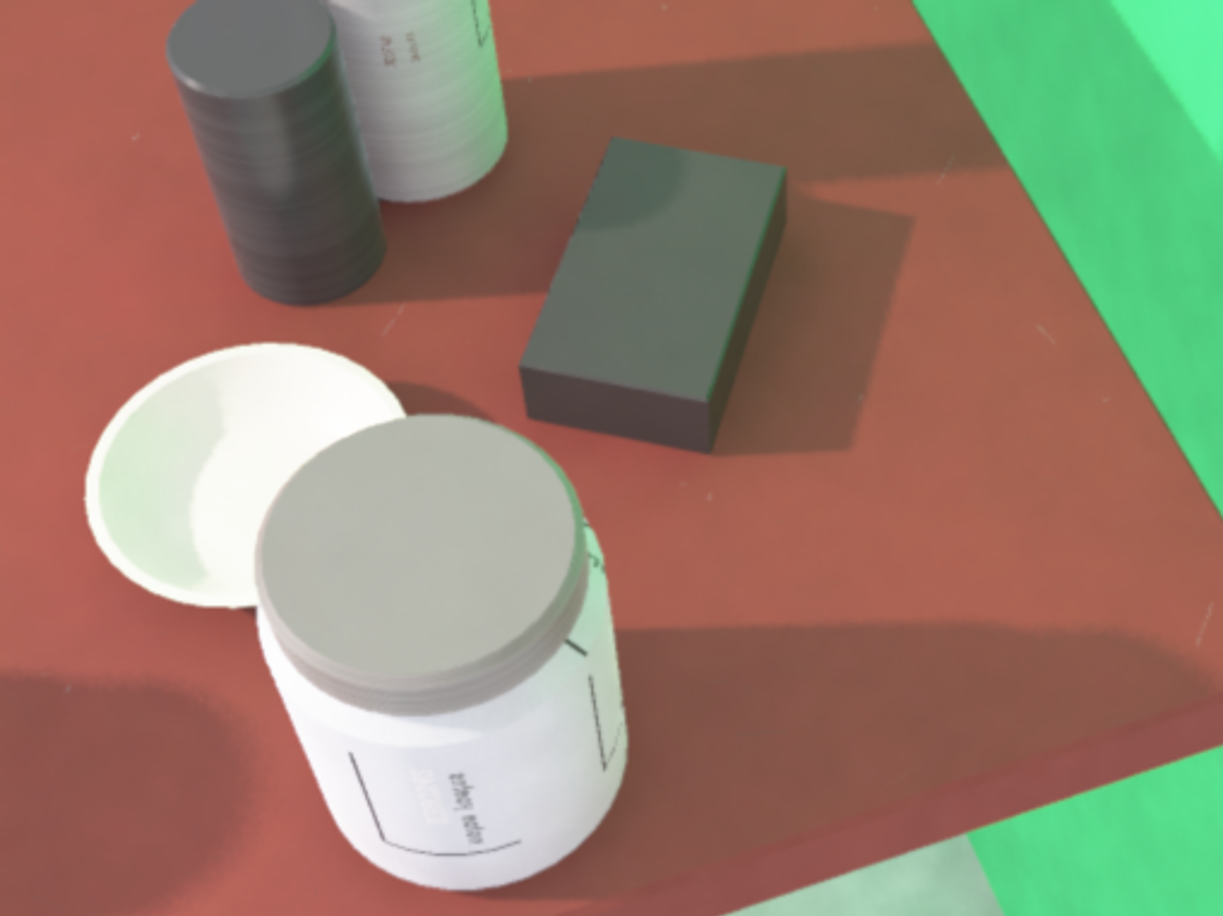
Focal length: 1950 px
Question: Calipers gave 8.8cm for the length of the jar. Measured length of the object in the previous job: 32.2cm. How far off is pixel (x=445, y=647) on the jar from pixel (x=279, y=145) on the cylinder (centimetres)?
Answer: Straight line: 14.7 cm.

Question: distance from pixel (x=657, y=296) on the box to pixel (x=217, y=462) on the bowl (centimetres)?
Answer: It comes to 10 cm.

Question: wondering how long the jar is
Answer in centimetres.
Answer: Using the given value, 8.8 cm.

